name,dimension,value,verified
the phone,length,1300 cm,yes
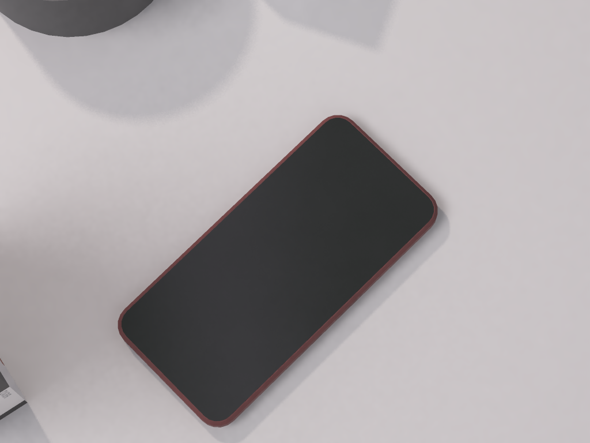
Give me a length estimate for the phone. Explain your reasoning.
1300 cm can't be right, so I'll go by the picture.
Depth ~ 82.3 cm
Edge pixels: (163, 380), (390, 157)
Span in pixels = sqrt((390 - 163)**2 + (380 - 157)**2) = 318 px
Focal length ~ 1710 px
True span = depth * span in pixels / focal length = 82.3 * 318 / 1710 = 15.3 cm
